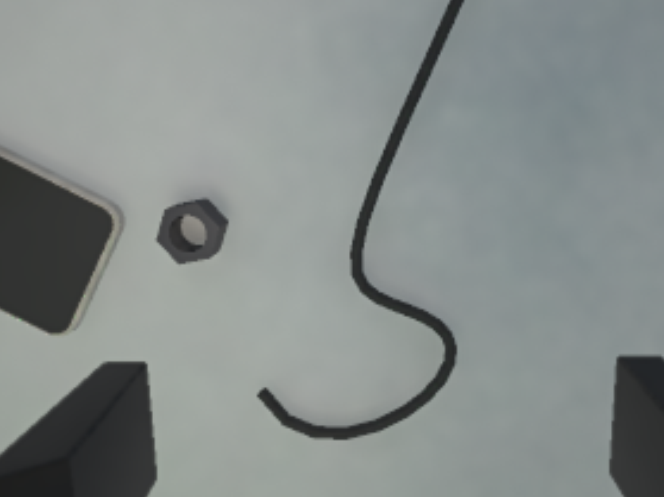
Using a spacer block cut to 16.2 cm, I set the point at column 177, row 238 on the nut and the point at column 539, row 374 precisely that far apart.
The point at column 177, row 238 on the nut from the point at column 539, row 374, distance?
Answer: 16.2 cm
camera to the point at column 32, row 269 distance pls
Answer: 24.2 cm
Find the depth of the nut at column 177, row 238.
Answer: 23.1 cm
